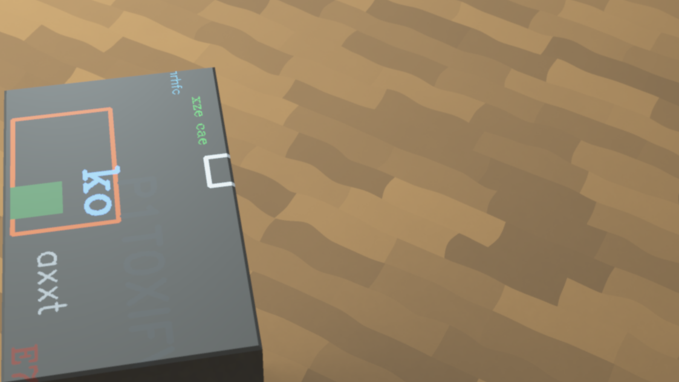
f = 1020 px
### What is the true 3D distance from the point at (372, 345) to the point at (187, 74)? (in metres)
about 0.18 m

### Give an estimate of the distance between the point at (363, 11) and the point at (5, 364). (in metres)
about 0.366 m

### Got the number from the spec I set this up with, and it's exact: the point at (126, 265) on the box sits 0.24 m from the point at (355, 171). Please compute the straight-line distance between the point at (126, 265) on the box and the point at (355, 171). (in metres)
0.24 m

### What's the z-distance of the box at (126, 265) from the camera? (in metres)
about 0.229 m

